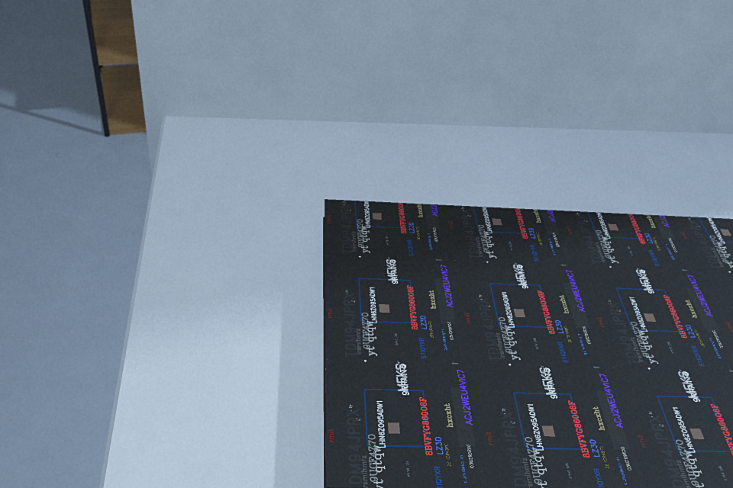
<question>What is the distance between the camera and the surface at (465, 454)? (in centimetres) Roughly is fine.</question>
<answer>29</answer>
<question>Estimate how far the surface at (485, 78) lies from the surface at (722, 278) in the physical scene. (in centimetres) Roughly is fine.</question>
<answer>17</answer>
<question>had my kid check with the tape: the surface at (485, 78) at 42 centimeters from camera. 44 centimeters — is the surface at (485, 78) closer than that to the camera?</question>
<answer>Yes</answer>
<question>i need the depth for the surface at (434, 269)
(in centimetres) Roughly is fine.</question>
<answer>34</answer>
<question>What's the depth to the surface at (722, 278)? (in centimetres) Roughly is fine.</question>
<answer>35</answer>
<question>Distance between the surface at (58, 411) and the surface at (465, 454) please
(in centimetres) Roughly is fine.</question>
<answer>88</answer>
